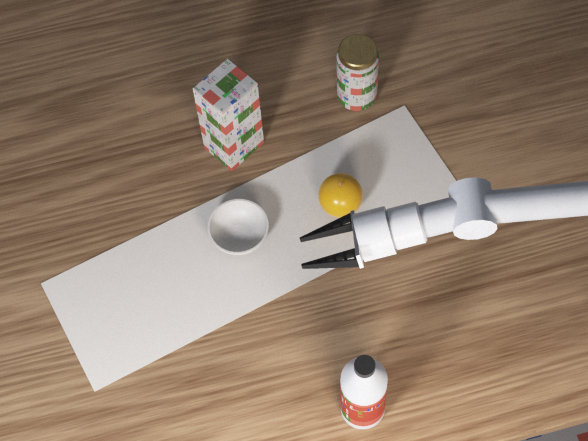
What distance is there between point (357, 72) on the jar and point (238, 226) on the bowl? 0.32 m
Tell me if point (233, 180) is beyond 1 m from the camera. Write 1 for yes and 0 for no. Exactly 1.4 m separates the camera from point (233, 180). 1
